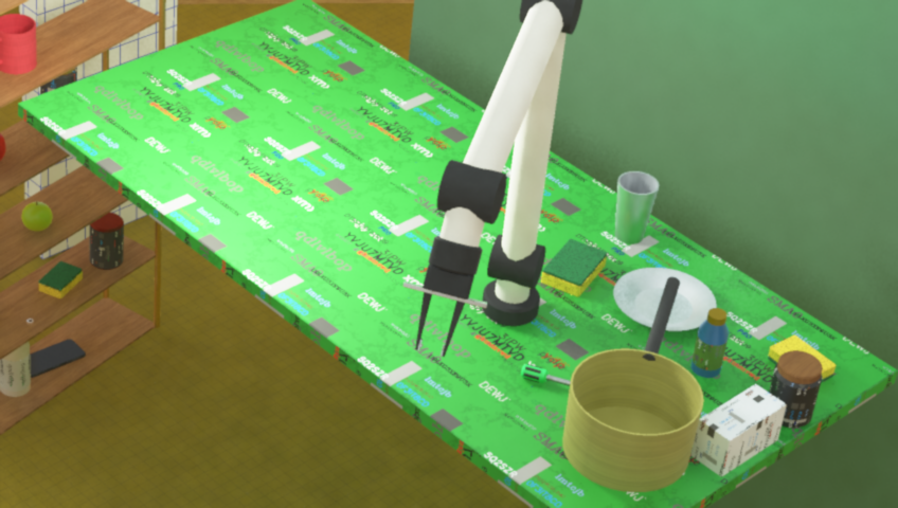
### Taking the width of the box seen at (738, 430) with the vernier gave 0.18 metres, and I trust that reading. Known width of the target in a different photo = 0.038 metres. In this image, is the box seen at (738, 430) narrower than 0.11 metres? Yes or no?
No

